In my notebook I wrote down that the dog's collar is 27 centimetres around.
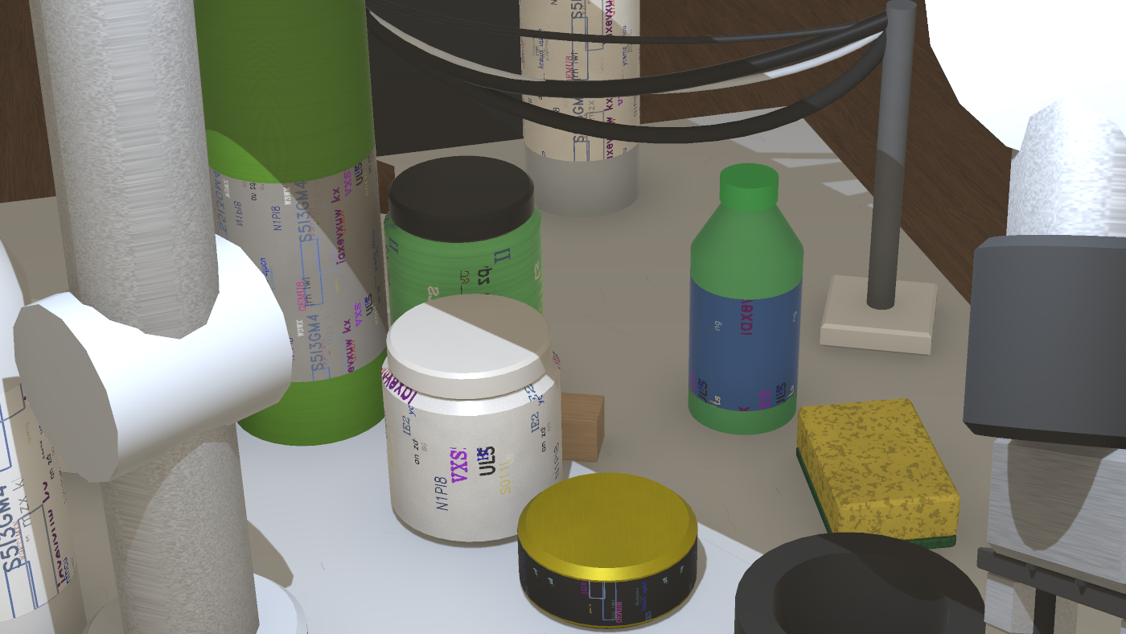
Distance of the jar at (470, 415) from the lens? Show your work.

Real size ≈ 8.5 cm
Opposite edges: (385, 421), (561, 417)
Size in the image = sqrt((561 - 385)^2 + (421 - 417)^2) = 176 px
Focal length ≈ 1980 px
Distance = focal length * real size / size in the image = 1980 * 8.5 / 176 = 95.6 cm
